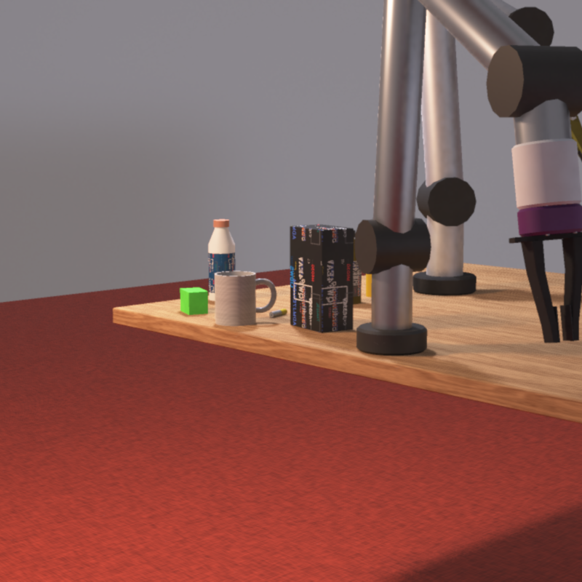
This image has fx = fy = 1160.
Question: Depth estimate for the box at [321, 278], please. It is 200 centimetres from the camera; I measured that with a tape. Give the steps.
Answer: Distance from the camera ≈ 200.0 cm (as stated)
No estimate is needed, so the answer is 200.0 cm.
